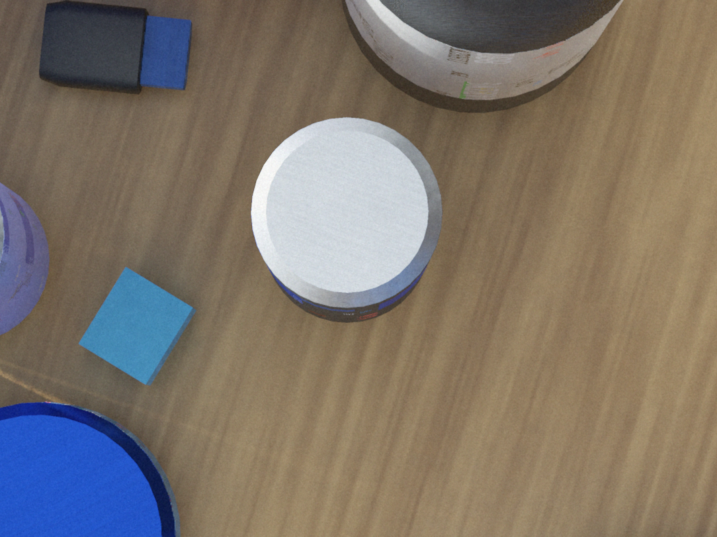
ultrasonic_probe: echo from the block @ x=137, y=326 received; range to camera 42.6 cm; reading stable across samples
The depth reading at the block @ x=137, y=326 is 42.6 cm.
